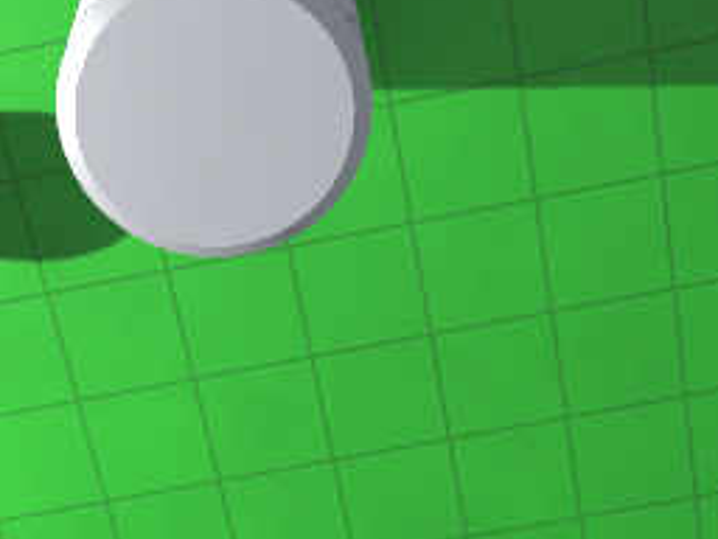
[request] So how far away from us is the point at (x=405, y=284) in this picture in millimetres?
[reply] 521 mm
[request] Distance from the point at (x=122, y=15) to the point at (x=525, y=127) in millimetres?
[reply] 172 mm
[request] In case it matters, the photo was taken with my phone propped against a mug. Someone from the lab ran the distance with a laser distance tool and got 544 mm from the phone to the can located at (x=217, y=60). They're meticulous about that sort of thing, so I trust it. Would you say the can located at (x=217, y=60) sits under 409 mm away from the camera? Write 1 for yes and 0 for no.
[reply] 0
